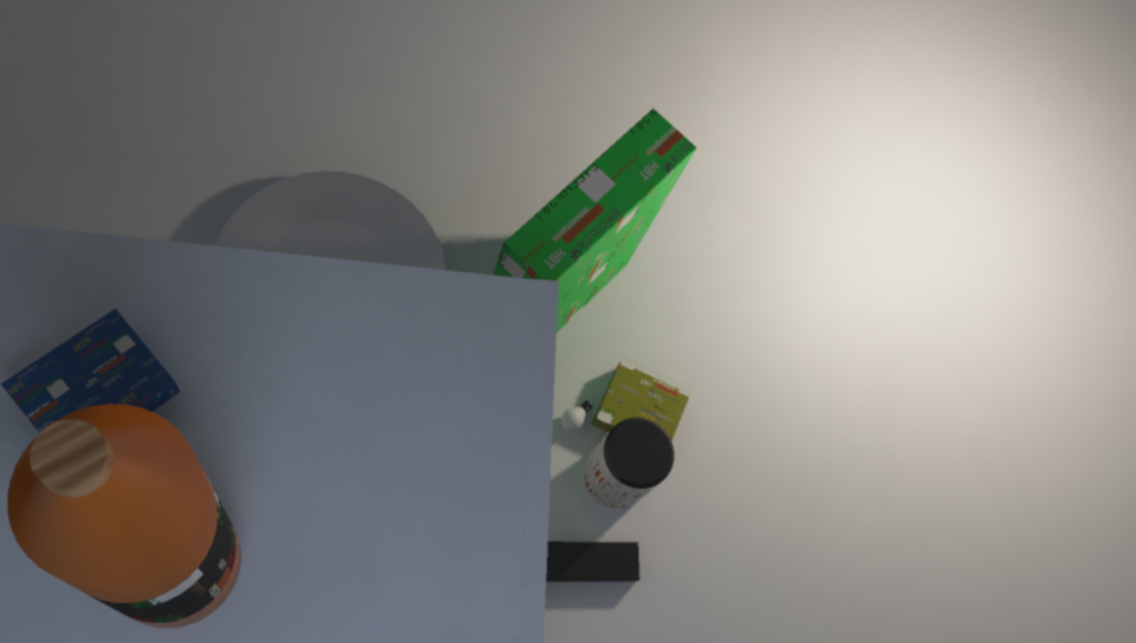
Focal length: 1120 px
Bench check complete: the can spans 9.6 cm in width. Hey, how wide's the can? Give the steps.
Real size = 9.6 cm (as stated)
So the width is 9.6 cm.
